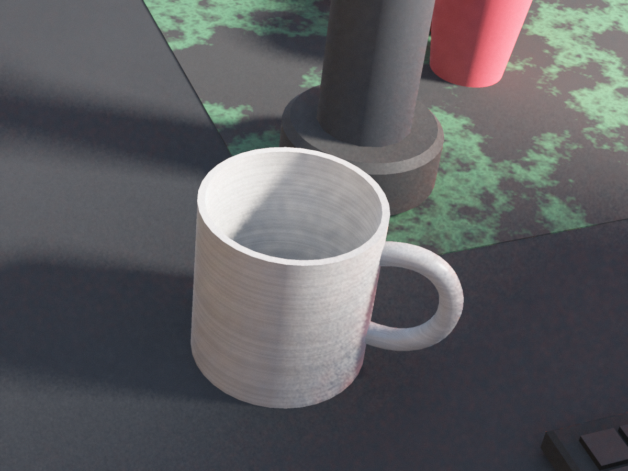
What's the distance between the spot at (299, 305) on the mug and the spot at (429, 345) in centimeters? ~7 cm
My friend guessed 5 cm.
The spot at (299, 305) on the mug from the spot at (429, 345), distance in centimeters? ~7 cm
